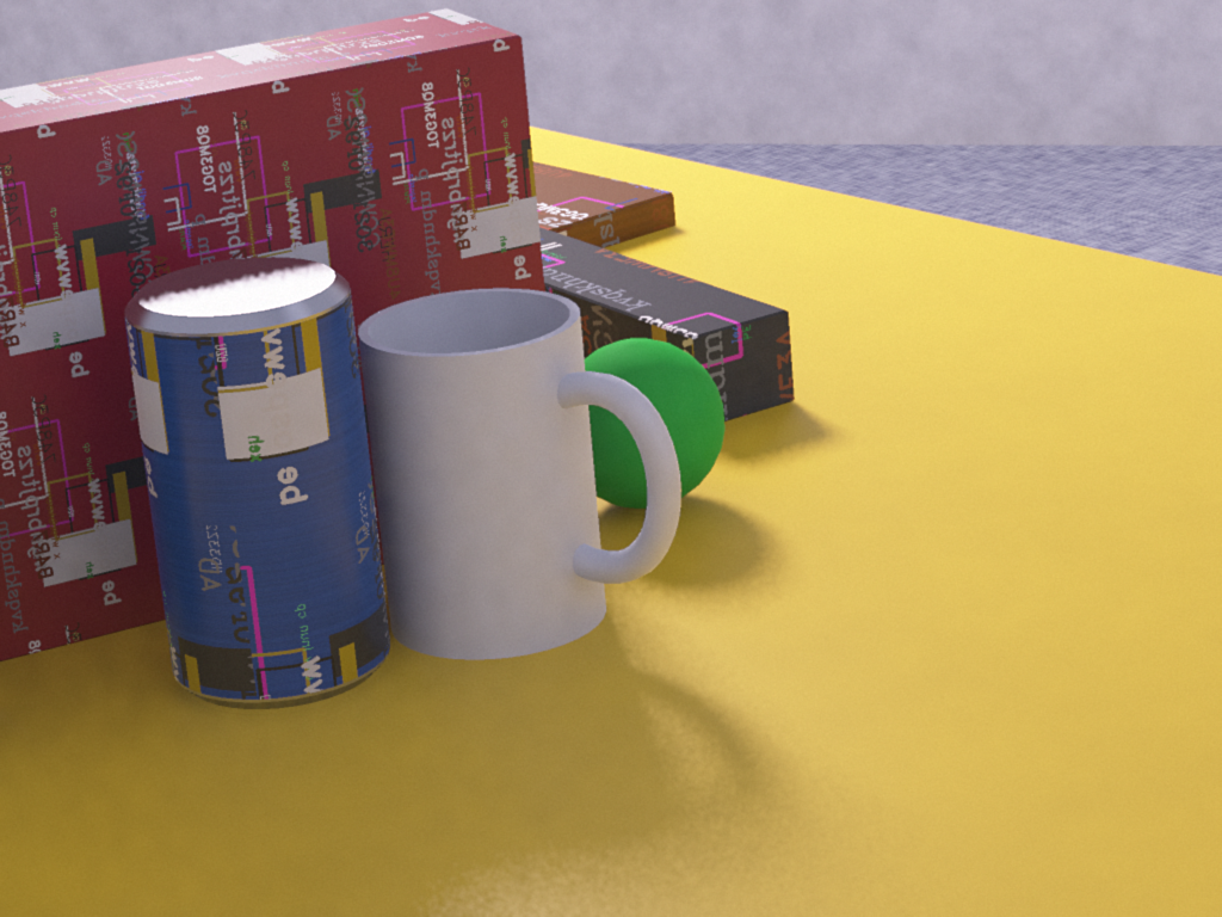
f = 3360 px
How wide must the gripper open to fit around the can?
approx. 2.5 inches
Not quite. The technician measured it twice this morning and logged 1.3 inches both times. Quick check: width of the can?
1.3 inches
